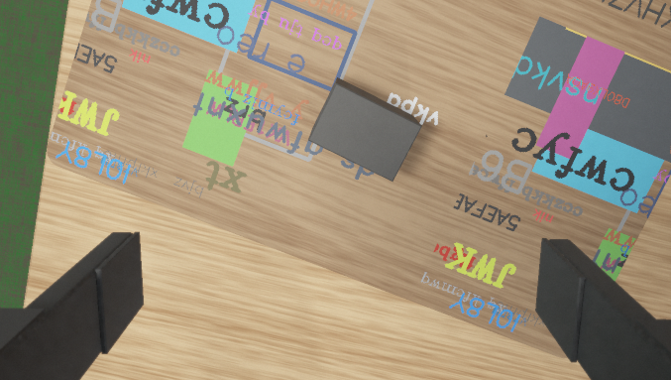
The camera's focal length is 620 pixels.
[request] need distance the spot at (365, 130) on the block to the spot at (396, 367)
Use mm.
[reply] 207
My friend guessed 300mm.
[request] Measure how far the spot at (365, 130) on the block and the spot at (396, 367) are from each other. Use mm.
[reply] 207
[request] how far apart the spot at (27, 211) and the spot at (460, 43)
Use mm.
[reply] 1008
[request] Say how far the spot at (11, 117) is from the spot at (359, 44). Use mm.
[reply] 927
